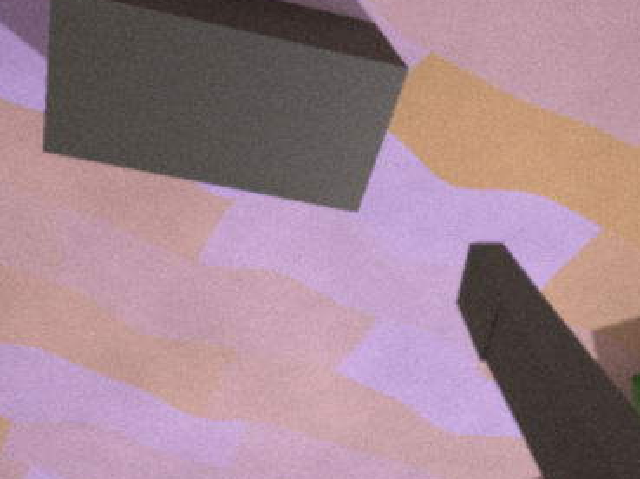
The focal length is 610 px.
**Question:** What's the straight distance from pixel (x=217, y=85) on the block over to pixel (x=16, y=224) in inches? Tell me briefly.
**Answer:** About 5.4 in apart.

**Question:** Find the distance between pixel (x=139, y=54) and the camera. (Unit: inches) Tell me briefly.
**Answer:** 6.6 in or so.

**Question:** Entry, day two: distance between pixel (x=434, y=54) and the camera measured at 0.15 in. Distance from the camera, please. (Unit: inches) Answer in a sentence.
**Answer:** Roughly 9.3 in. The 0.15 in figure must have the wrong number or unit.

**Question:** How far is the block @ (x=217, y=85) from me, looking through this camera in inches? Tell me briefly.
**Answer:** Its depth is about 6.9 in.

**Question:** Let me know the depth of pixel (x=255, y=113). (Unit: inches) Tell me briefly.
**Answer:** About 7.1 in.

